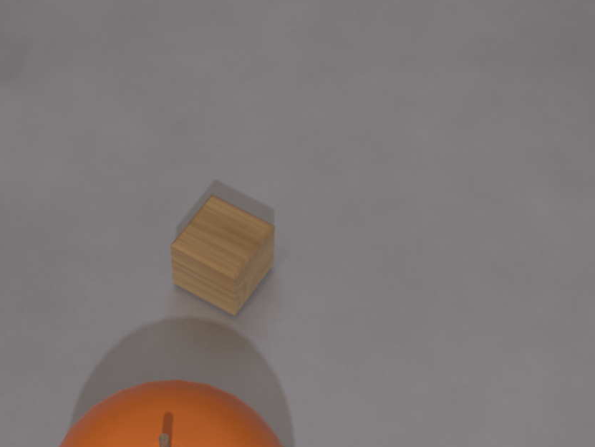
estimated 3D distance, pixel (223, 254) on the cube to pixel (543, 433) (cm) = 11.3
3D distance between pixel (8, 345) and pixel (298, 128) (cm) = 13
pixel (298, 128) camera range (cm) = 45.7
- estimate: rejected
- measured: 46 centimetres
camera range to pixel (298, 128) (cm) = 46
